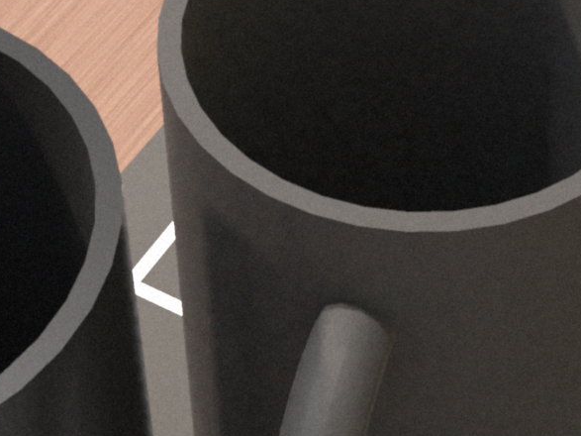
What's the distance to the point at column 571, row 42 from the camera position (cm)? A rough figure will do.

28

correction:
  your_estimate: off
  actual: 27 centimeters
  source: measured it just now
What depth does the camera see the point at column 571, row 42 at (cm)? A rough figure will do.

27

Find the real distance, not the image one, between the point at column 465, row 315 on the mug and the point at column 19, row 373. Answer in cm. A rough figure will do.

6

